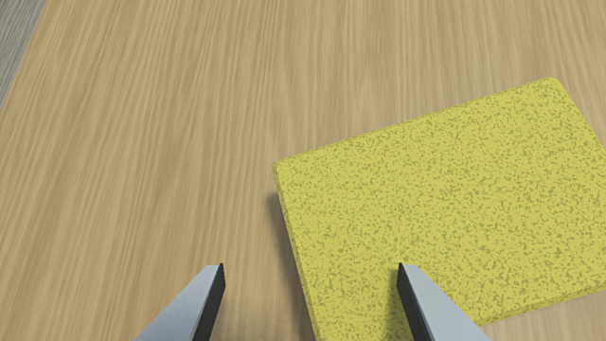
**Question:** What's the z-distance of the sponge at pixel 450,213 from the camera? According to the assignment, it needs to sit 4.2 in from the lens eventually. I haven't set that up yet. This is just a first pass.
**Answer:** 4.7 in

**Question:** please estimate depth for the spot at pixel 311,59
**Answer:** 7.5 in

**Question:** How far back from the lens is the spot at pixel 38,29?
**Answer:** 8.9 in

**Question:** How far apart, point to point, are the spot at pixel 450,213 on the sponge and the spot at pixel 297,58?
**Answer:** 4.5 in

